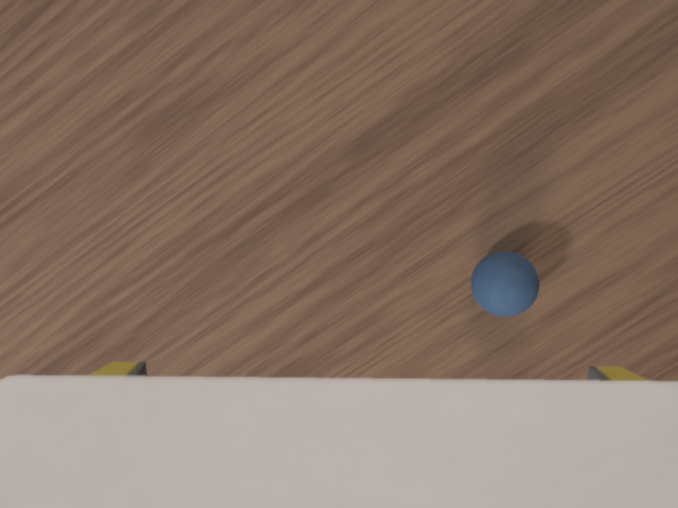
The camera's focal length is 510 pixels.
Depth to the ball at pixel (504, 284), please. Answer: 29.2 centimetres
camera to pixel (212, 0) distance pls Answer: 28.5 centimetres
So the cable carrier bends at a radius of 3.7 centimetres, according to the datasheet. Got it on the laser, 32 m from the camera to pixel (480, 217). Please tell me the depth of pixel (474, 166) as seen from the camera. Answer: 31.2 centimetres
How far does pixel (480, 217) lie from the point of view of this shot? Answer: It looks closer to 32 centimetres, so I'd double-check that 32 m.
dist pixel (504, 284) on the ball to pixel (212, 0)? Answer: 23 centimetres
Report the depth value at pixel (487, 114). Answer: 30.4 centimetres
